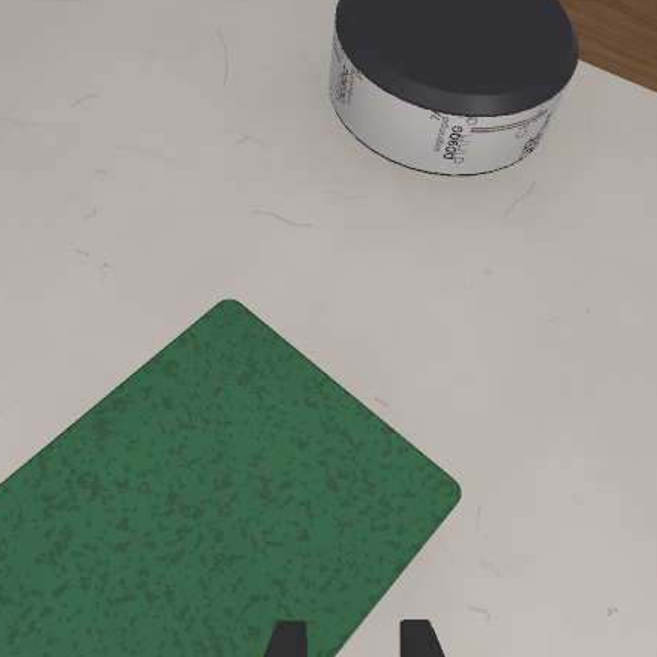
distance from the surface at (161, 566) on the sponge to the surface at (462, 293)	12.9 cm
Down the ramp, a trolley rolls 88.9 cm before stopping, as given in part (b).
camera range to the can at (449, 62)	21.6 cm
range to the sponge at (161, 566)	12.6 cm
